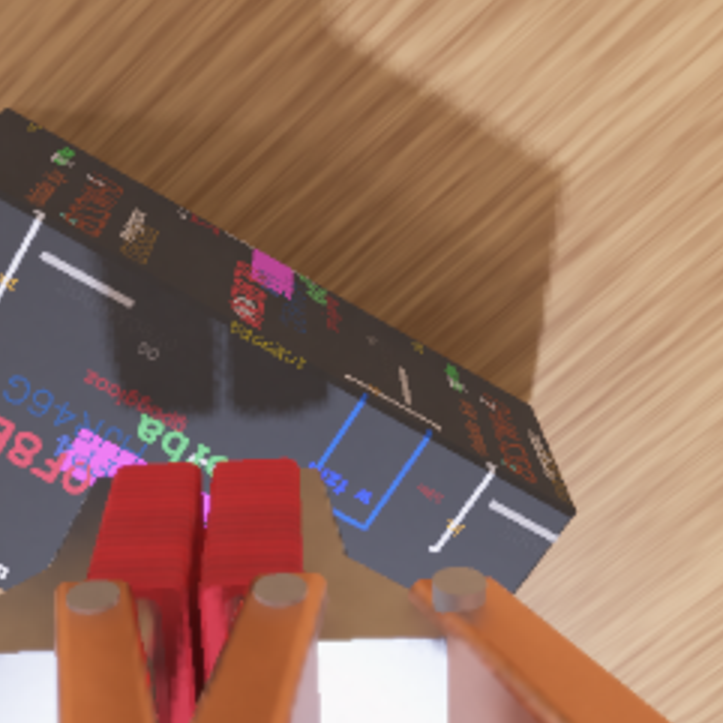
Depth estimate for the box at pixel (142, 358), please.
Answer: 149 mm
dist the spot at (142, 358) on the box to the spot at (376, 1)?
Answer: 60 mm
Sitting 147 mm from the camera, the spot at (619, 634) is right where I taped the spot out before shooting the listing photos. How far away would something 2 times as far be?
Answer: 294 mm
